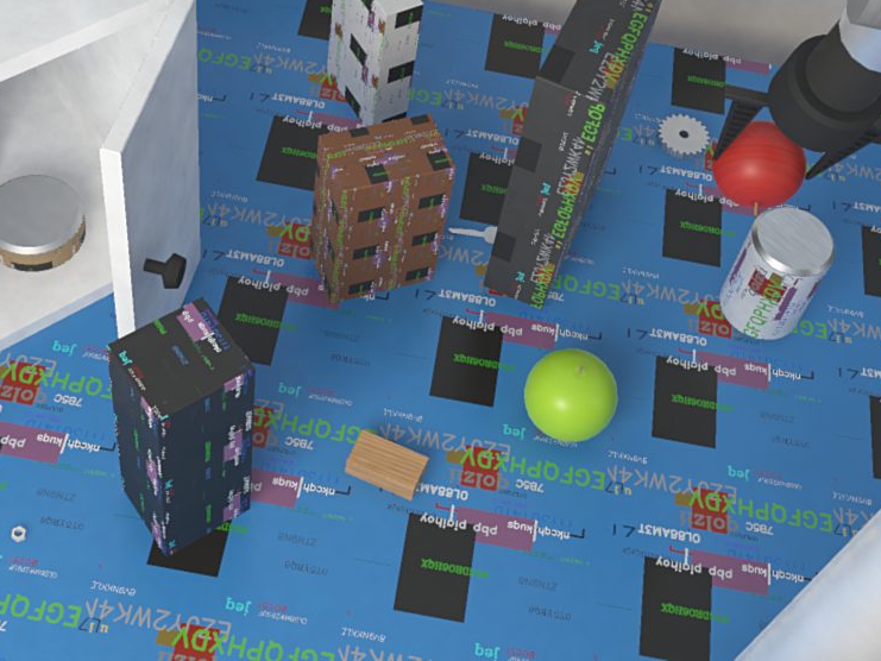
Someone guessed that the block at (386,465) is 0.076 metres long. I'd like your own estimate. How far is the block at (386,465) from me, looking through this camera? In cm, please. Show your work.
Actual span ≈ 6.0 cm
Endpoints: (352, 450), (420, 479)
Apparent span = √((420 − 352)² + (479 − 450)²) = 74 px
Focal length ≈ 1460 px
Depth = focal length × actual span ÷ apparent span = 1460 × 6.0 ÷ 74 = 118.4 cm
